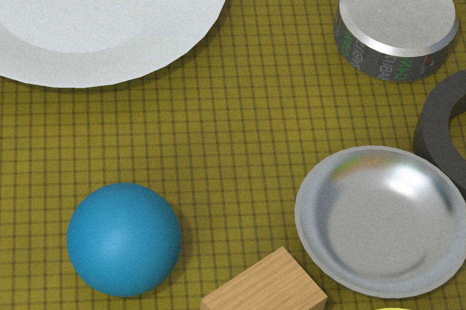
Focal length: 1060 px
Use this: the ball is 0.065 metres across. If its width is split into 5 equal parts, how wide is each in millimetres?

13 mm.

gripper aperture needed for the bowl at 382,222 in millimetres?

110 mm.

